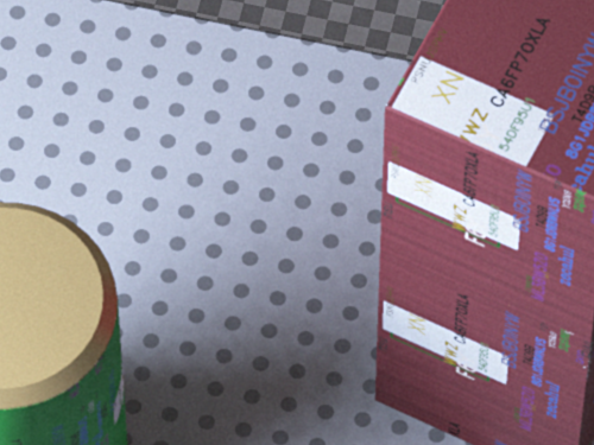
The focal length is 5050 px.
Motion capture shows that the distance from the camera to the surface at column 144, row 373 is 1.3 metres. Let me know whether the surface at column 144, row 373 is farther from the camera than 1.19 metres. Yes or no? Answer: Yes
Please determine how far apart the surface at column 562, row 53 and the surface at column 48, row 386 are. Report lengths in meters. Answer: 0.14
